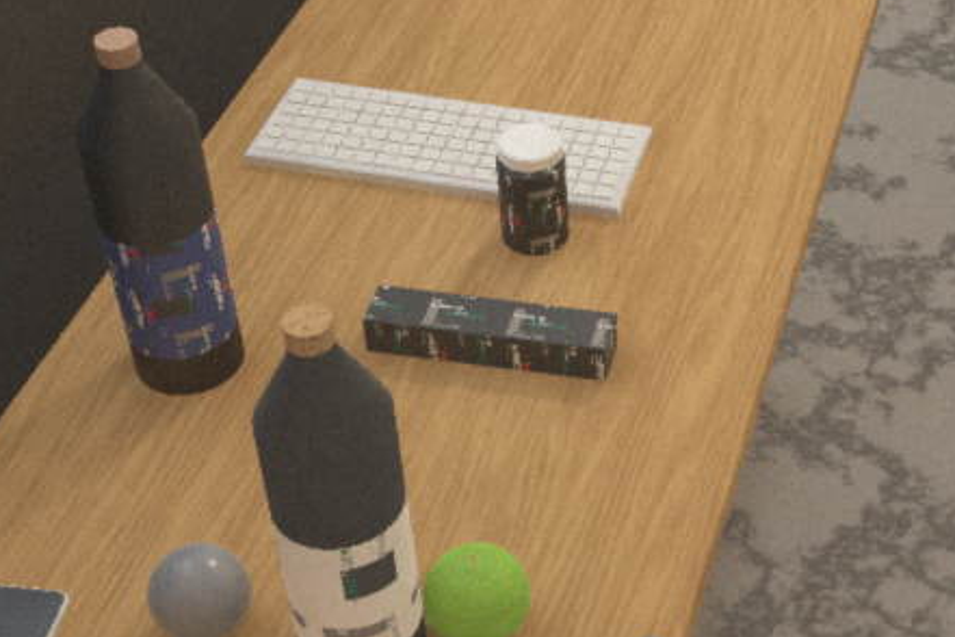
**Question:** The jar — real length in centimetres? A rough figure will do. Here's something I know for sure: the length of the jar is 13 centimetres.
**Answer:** 13 centimetres

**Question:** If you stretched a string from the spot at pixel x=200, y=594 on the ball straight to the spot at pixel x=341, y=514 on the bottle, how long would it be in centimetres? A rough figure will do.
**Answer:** 20 centimetres

